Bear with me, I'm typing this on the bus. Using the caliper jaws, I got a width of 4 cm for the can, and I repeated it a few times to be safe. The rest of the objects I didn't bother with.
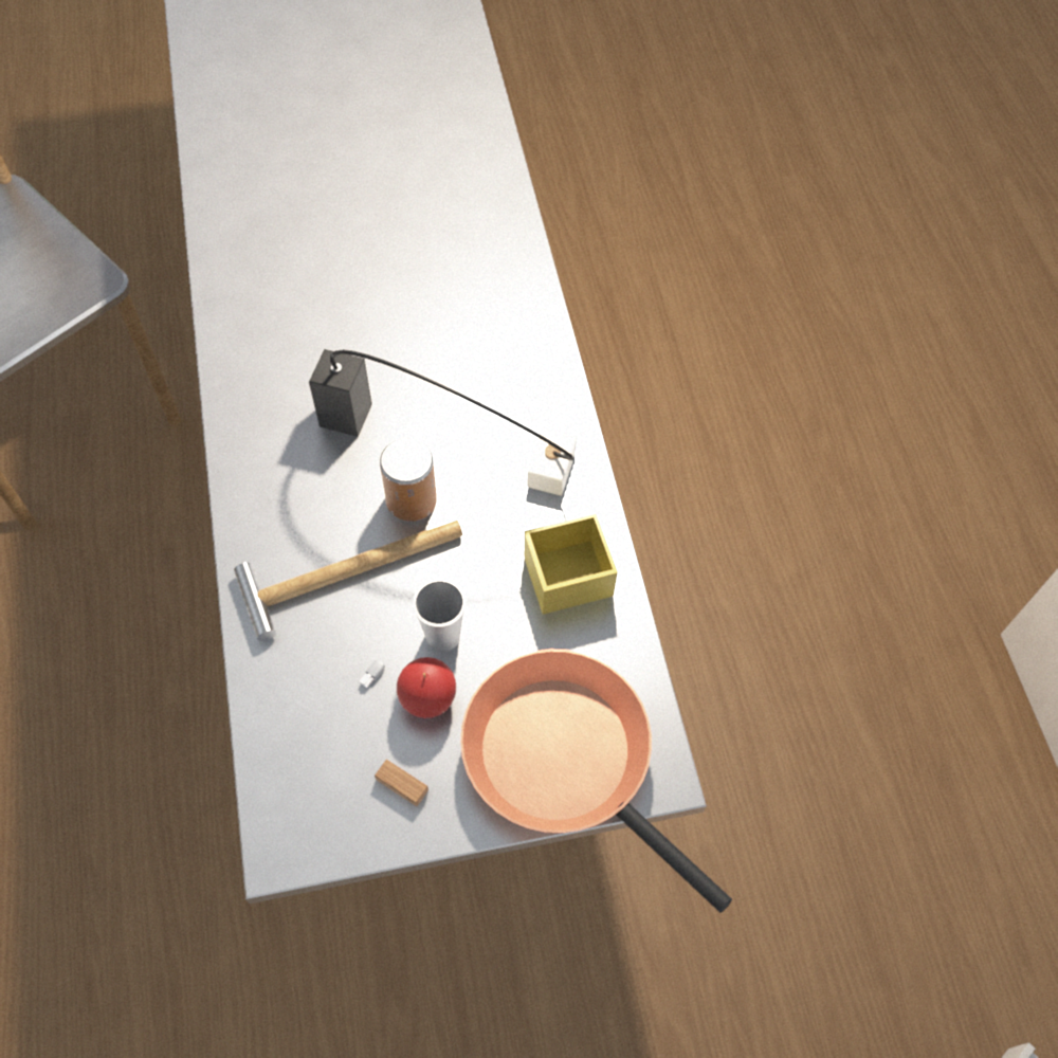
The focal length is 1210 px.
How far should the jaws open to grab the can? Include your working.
Physical span = 4.0 cm (as stated)
No estimate is needed, so the answer is 4.0 cm.
